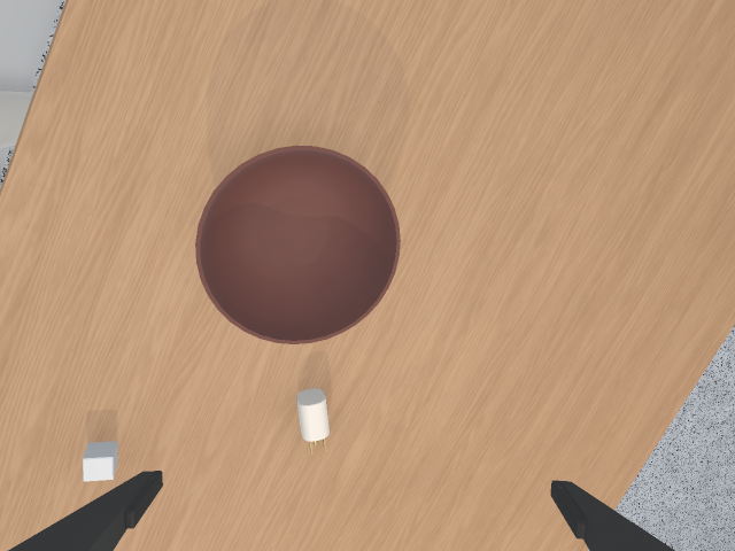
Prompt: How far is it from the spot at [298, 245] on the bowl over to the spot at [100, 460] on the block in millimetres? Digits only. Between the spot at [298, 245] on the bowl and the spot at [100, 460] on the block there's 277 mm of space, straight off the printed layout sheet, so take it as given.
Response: 277

